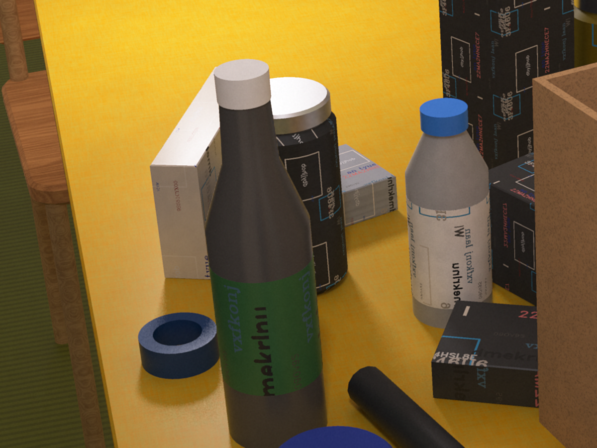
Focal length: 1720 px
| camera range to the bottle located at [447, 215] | 42.4 inches. |
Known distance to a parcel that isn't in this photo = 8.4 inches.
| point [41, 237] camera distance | 105.6 inches. |
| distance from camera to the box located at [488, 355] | 40.7 inches. |
